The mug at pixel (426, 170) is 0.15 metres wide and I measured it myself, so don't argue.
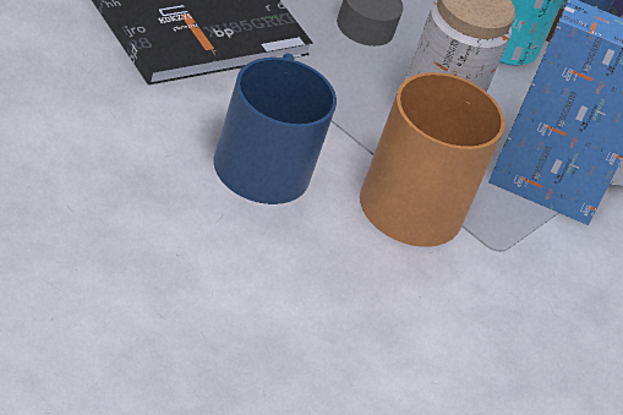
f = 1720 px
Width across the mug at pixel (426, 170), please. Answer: 0.15 metres
